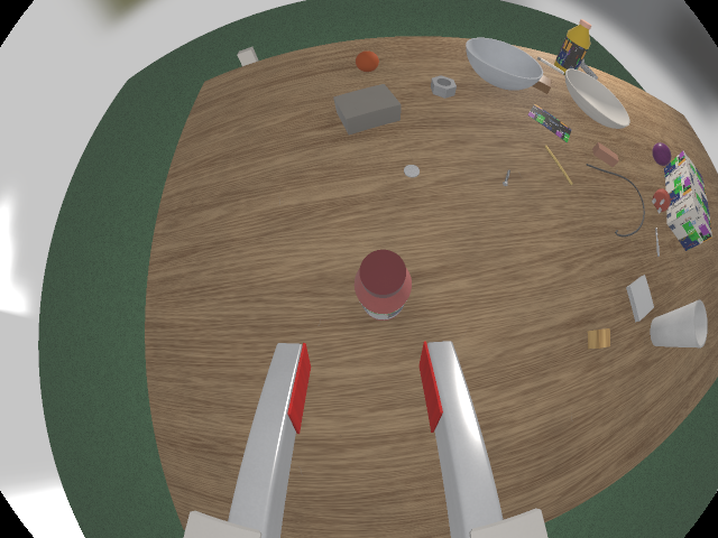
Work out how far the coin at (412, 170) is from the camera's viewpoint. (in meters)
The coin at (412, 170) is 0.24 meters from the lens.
0.24

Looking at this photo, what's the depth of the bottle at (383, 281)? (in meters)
0.125

